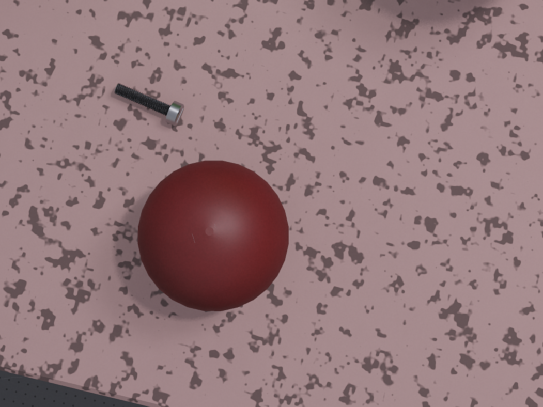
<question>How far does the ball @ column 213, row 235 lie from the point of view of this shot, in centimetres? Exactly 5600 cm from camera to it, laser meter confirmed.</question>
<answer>Roughly 30.8 cm. The 5600 cm figure must have the wrong number or unit.</answer>
